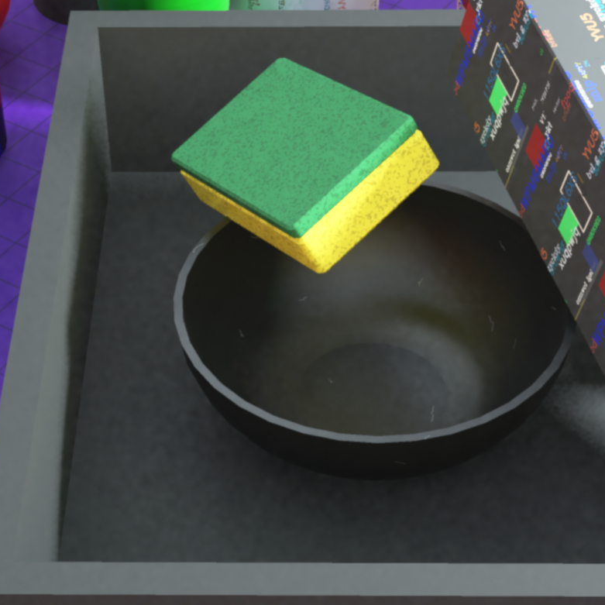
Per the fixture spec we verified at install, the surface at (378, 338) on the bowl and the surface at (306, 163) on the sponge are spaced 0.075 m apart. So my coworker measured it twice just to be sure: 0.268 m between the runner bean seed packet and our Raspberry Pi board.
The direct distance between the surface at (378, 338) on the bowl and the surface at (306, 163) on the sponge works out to 0.075 m.
